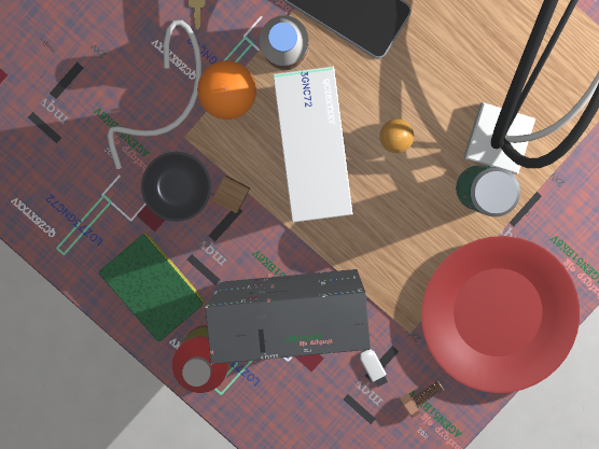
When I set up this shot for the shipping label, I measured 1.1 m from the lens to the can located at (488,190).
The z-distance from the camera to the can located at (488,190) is 1.1 m.
